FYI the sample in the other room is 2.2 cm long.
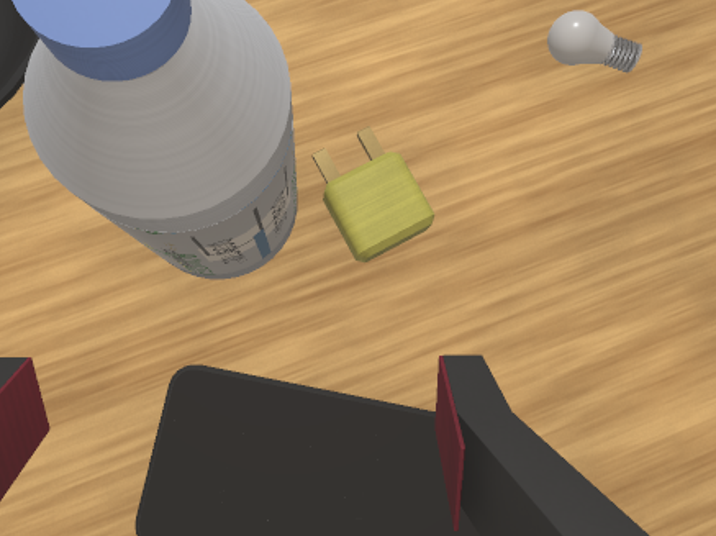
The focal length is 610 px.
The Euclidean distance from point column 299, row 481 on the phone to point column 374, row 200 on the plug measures 11.7 cm.
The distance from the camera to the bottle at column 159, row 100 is 12.7 cm.
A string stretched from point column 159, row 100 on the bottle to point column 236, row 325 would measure 14.5 cm.
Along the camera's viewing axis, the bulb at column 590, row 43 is 27 cm out.
